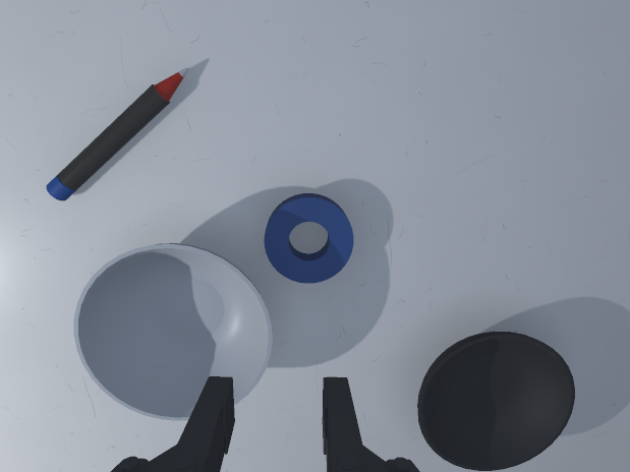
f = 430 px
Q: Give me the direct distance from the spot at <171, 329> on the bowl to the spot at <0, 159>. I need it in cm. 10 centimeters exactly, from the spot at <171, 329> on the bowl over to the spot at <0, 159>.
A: 10 centimeters
